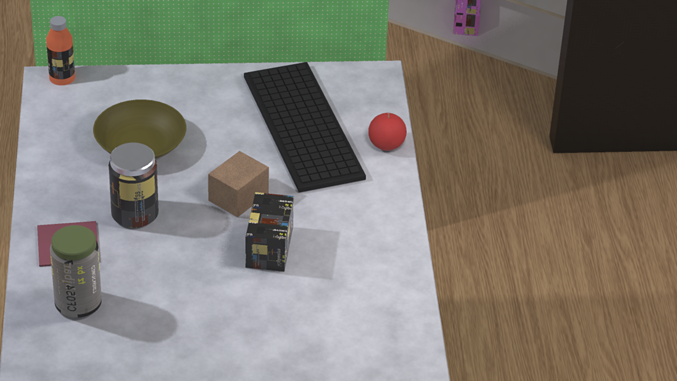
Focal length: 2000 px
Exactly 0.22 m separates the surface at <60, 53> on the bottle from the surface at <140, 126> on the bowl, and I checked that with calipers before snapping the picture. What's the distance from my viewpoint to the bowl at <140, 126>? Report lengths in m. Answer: 3.86 m
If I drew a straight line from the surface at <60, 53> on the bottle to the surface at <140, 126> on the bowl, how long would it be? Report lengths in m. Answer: 0.22 m
